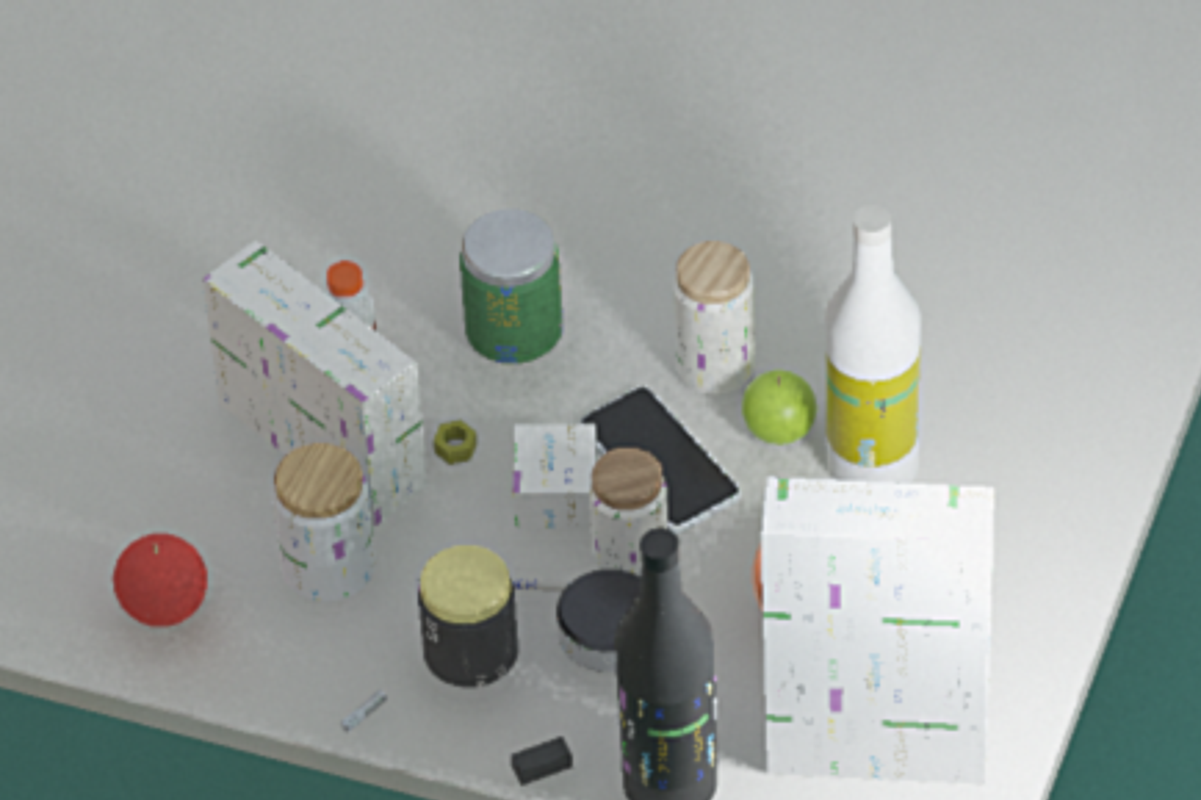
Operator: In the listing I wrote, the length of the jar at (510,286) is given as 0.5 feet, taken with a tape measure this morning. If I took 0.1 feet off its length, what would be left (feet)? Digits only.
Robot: 0.4
